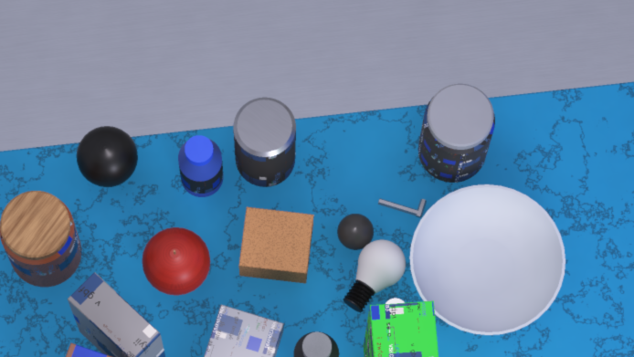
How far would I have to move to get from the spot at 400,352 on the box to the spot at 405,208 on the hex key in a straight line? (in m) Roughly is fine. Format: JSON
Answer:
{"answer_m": 0.3}
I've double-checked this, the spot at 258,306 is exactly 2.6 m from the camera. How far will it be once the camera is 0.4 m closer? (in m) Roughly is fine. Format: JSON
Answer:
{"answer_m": 2.2}
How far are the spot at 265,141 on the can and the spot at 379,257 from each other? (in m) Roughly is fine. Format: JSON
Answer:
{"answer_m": 0.2}
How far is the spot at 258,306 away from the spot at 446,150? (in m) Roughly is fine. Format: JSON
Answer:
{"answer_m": 0.3}
